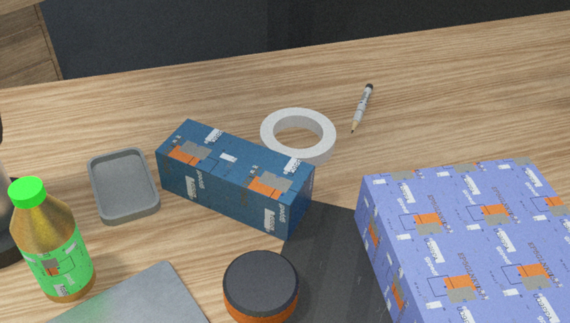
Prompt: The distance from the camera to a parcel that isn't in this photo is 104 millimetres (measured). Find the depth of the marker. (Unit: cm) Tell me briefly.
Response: Roughly 81.6 cm from the viewpoint.

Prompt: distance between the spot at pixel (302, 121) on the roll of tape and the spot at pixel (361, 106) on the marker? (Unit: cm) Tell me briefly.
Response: roughly 10.7 cm

